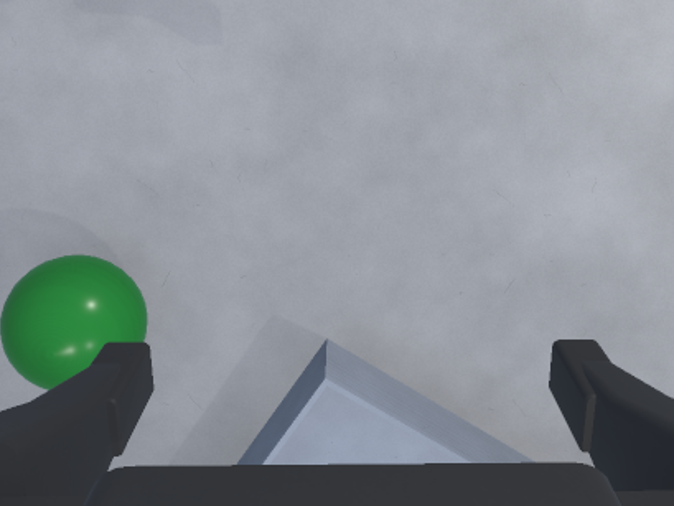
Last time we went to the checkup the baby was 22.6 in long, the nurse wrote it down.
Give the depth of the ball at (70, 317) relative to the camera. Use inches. 10.9
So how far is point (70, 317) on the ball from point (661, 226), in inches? 10
